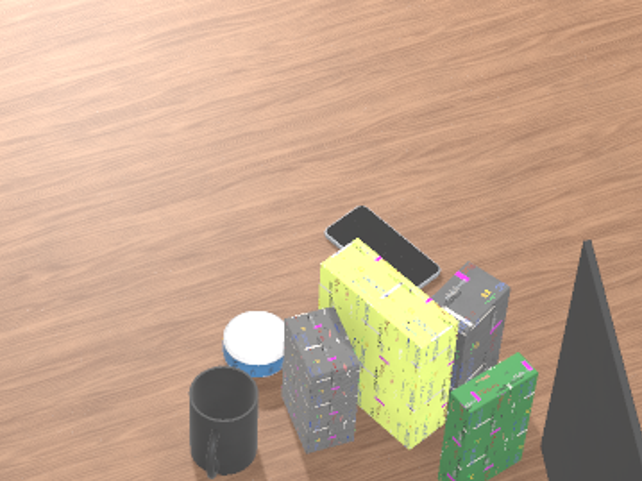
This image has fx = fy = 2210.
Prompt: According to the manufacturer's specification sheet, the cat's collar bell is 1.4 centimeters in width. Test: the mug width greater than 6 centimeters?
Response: yes

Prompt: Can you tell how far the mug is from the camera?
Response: Approximately 269 centimeters.

